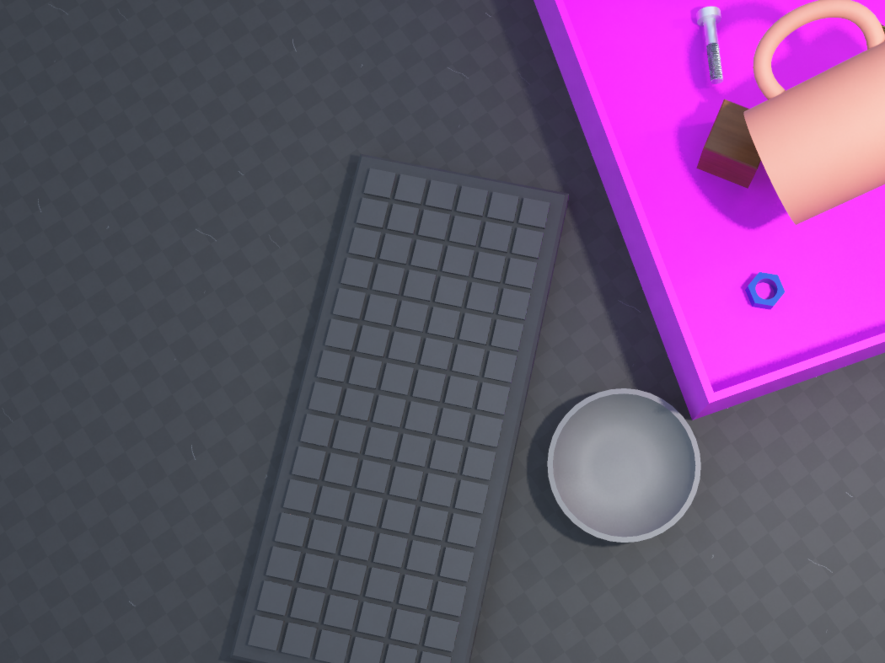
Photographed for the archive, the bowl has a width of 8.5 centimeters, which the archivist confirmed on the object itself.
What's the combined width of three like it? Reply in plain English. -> That would be 25.5 centimeters.
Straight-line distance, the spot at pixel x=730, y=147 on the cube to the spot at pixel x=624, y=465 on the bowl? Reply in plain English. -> Straight line: 19.5 centimeters.
